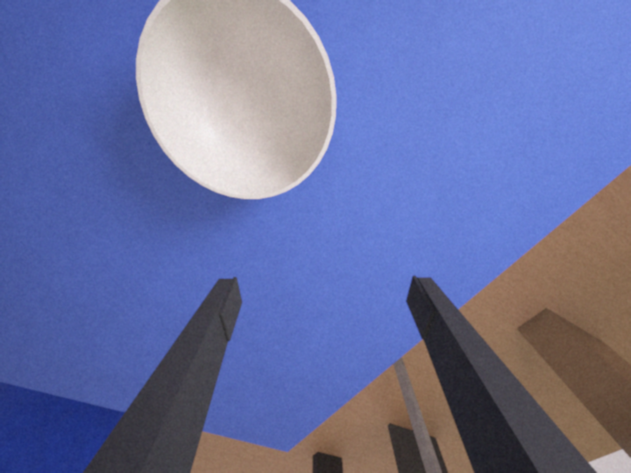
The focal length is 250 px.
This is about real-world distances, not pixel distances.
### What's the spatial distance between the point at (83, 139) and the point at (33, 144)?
~4.9cm.

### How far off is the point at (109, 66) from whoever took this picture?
~21cm.

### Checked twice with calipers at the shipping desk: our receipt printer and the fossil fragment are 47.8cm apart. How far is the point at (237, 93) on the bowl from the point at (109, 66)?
~10.7cm.

